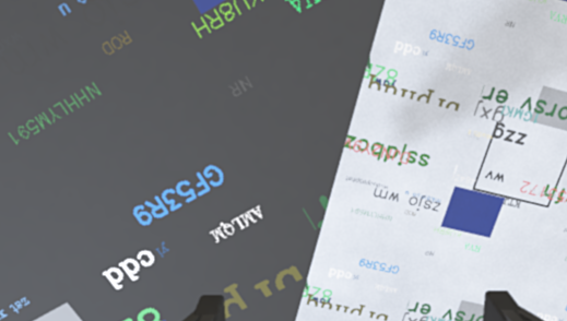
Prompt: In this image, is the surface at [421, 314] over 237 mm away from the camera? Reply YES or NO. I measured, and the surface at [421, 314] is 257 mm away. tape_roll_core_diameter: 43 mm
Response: YES

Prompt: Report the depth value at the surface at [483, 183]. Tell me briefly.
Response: 239 mm from the camera.

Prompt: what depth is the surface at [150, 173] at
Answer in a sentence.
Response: The camera is 241 mm from the surface at [150, 173].

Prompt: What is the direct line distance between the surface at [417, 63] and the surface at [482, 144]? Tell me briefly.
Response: 47 mm

